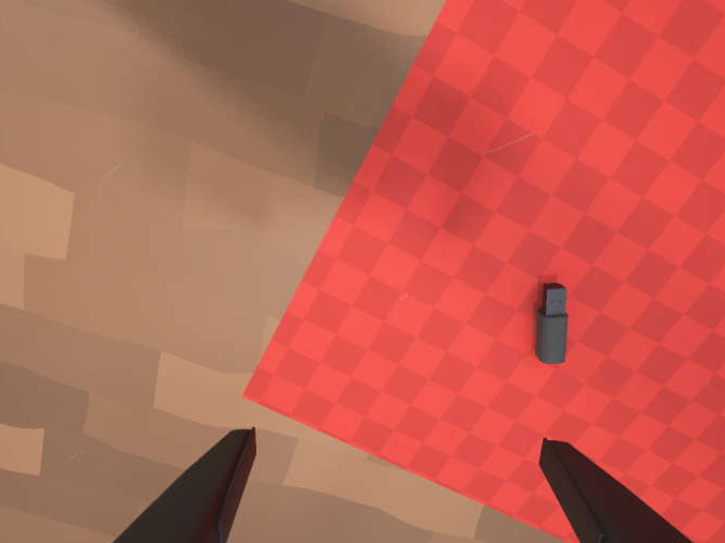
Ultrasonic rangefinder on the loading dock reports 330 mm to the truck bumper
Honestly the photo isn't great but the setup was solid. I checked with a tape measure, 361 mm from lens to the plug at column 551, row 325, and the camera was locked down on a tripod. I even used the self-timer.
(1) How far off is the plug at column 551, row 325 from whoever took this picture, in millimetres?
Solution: 361
